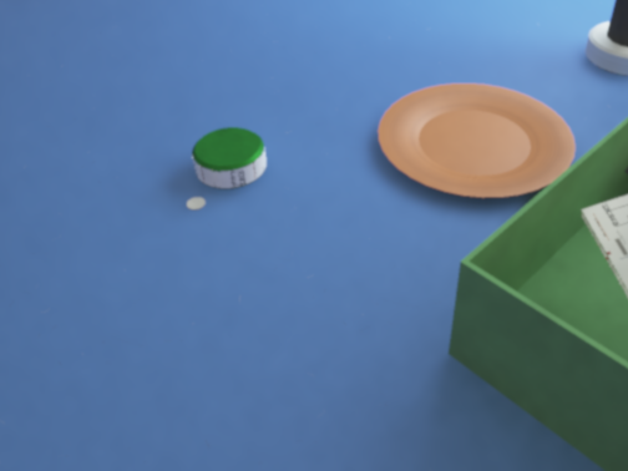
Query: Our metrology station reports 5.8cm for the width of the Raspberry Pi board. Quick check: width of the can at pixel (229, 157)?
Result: ~8.1cm
